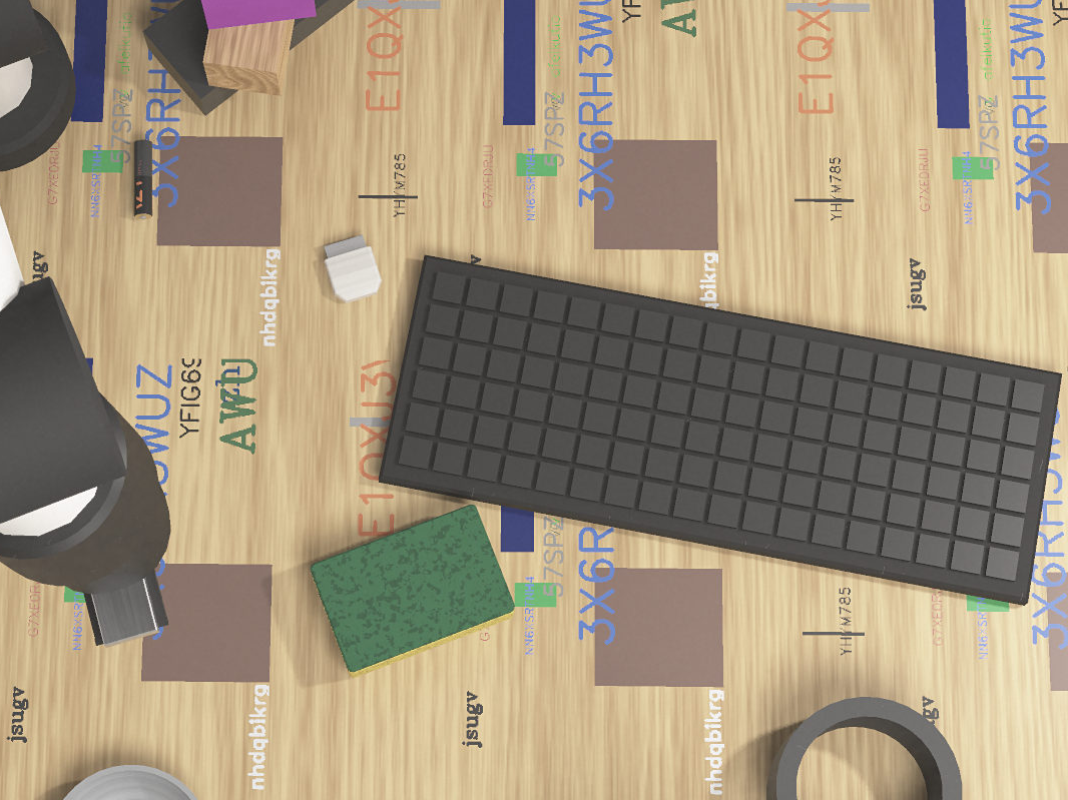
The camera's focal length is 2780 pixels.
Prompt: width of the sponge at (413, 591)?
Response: 7 cm or so.

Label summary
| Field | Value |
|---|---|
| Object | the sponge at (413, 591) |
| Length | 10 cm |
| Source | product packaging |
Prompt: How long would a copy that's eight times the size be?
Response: That comes to 80 cm.

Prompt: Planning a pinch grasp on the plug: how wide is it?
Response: 3 cm wide.

